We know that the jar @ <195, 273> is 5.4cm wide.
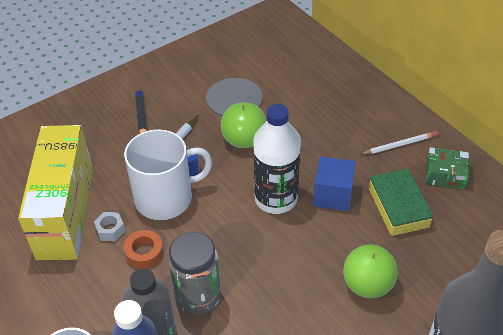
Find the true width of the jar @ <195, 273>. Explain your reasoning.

Actual span = 5.4 cm (your figure)
So the width is 5.4 cm.
